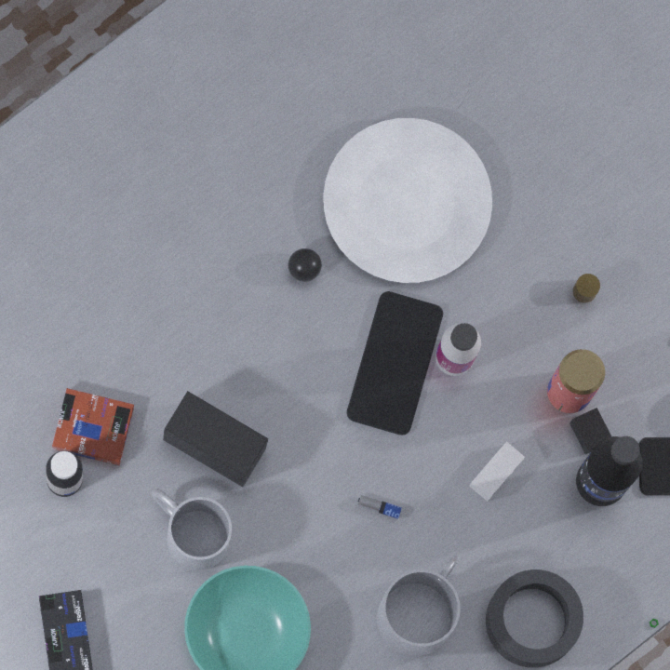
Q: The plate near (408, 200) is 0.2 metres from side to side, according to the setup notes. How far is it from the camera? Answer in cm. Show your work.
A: Actual span = 20.0 cm (given)
Endpoints: (324, 200), (491, 200)
Apparent span = 491 − 324 = 167 px
Focal length ≈ 4240 px
Depth = focal length × actual span / apparent span = 4240 × 20.0 / 167 = 507.8 cm
